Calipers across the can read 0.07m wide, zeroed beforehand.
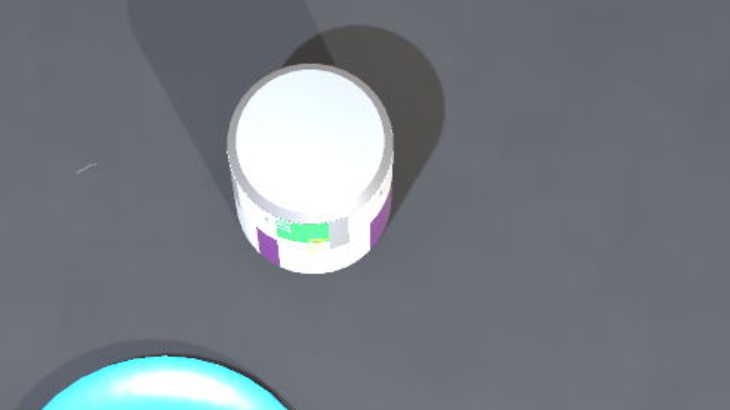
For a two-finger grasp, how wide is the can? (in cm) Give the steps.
Physical span = 7.0 cm (given)
Answer: 7.0 cm
